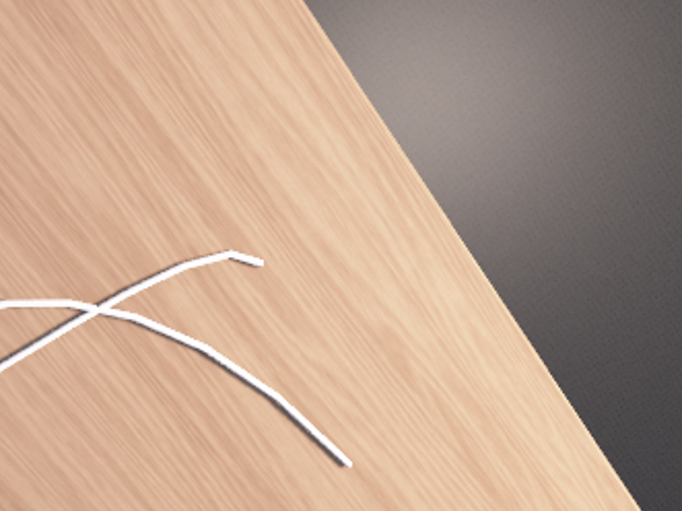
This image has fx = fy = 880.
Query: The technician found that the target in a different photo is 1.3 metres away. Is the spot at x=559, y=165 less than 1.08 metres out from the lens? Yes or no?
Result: no
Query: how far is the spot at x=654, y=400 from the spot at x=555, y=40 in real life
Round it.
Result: Roughly 0.55 metres in a straight line.
